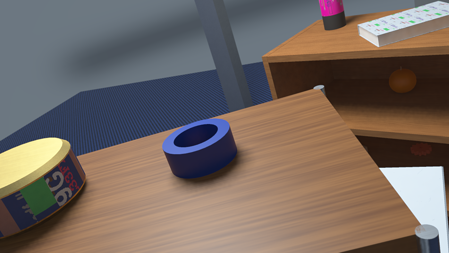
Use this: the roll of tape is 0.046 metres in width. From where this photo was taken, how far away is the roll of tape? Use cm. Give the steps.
Physical size = 4.6 cm (from the question)
Endpoints: (167, 159), (233, 137)
Size in pixels = √((233 - 167)² + (159 - 137)²) = 70 px
Focal length ≈ 400 px
Distance = focal length · physical size / size in pixels = 400 · 4.6 / 70 = 26.3 cm
